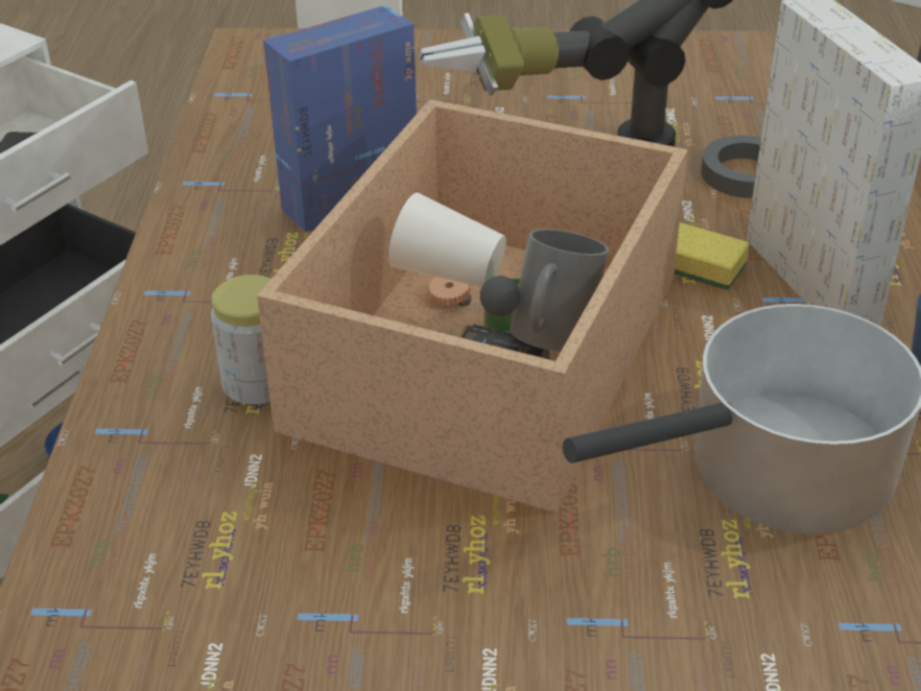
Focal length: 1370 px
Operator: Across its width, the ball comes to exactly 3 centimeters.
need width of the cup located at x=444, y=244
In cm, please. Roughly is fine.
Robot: 5 centimeters
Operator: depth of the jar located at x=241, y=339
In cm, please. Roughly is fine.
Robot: 106 centimeters
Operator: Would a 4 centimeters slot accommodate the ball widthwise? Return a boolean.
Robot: True
